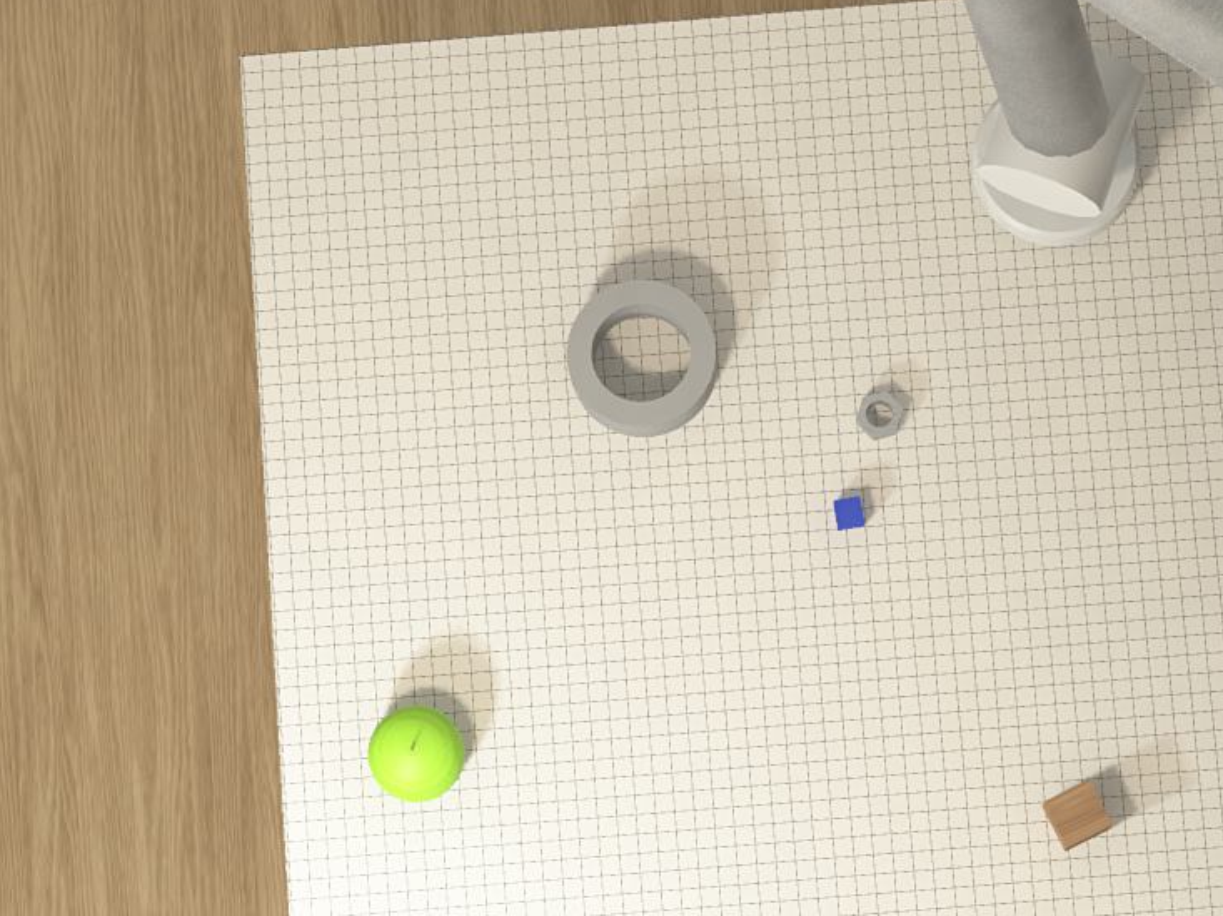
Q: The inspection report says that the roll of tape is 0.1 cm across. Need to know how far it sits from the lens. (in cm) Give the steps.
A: 0.1 cm can't be right, so I'll go by the picture.
True span ~ 11.3 cm
Edges: (568, 358), (716, 358)
Apparent span = 716 - 568 = 148 px
Focal length ~ 4770 px
Depth = focal length * true span / apparent span = 4770 * 11.3 / 148 = 364.2 cm
